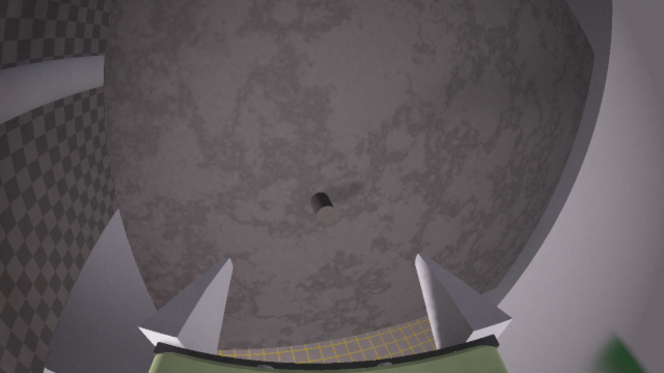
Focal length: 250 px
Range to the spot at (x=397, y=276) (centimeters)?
It's about 35.7 cm away.

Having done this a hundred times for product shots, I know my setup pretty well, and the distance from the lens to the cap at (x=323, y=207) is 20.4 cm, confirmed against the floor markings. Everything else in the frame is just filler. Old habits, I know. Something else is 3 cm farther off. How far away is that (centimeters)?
That comes to 23.4 cm.

